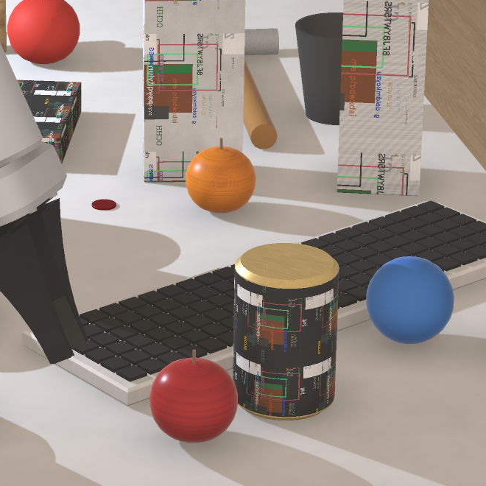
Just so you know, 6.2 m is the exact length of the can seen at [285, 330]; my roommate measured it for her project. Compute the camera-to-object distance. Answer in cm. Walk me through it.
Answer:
6.2 m can't be right, so I'll go by the picture.
Real size: about 12.7 cm
Edges: (284, 420), (287, 243)
Size in the image = sqrt((287 - 284)^2 + (420 - 243)^2) = 177 px
Focal length: about 2390 px
Depth = focal length * real size / size in the image = 2390 * 12.7 / 177 = 171.5 cm
